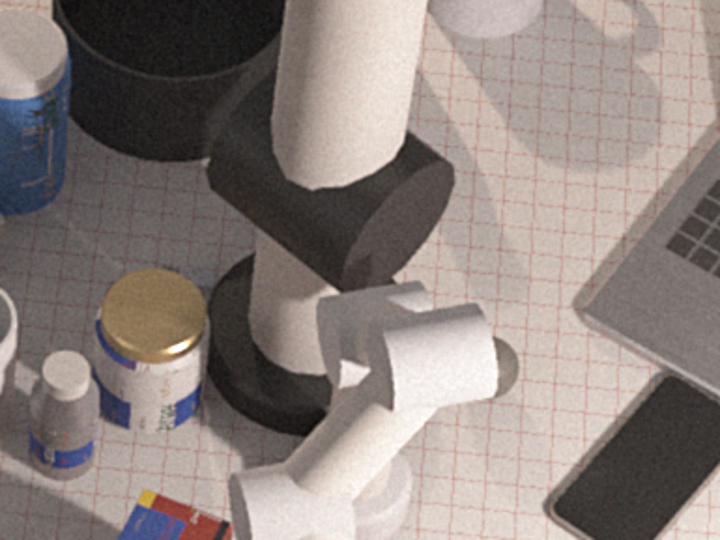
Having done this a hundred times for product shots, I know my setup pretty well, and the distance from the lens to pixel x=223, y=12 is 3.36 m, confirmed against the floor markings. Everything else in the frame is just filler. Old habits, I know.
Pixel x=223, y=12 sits 3.36 m from the camera.
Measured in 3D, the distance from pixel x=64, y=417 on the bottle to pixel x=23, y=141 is 0.24 m.
